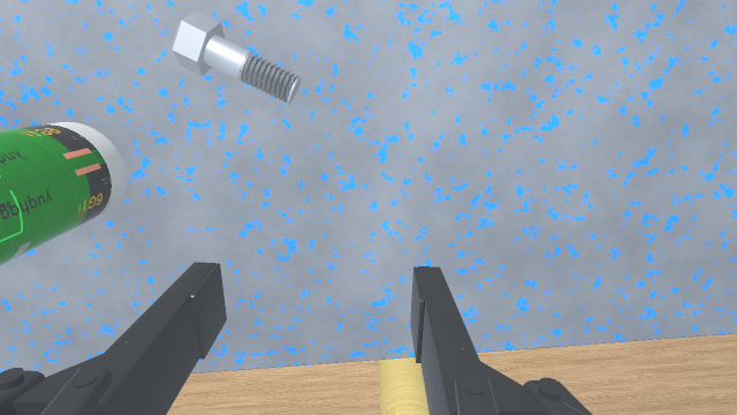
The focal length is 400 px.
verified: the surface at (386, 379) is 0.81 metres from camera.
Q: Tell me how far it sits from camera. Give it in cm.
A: 81 cm
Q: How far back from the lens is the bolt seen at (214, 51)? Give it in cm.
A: 22.5 cm
